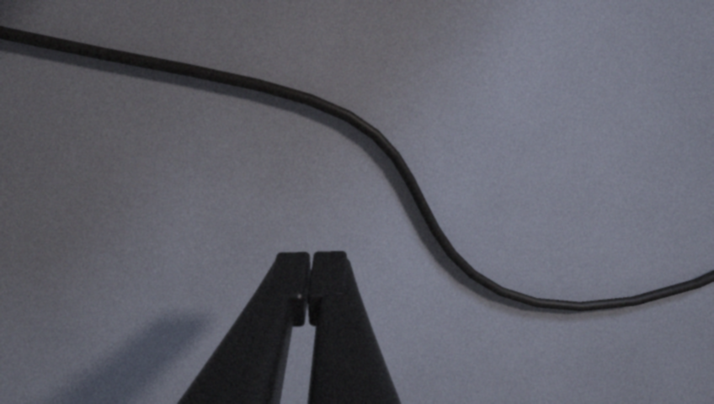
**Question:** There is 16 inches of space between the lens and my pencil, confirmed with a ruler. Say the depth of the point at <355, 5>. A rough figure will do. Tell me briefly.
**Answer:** Approximately 5 inches.

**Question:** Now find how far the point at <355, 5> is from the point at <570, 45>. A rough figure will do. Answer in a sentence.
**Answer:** I'd say 3 inches.

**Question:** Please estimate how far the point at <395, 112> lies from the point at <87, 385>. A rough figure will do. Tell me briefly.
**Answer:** Around 7 inches, point to point.

